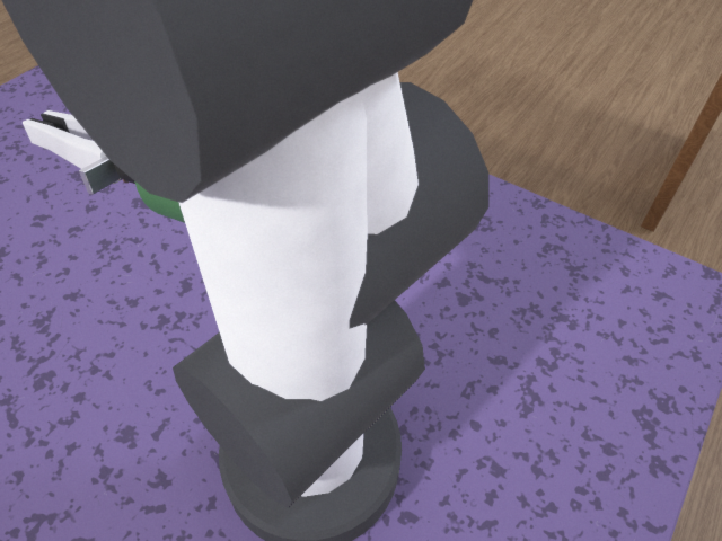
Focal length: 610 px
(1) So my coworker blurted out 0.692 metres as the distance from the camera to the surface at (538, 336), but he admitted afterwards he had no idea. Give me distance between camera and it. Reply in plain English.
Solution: About 0.533 metres from the camera.
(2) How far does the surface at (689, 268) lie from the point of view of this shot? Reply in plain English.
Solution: 0.585 metres, roughly.
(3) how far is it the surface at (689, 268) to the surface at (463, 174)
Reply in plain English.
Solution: ~0.391 metres
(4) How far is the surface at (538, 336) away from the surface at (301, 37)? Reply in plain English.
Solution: About 0.44 metres, straight-line.
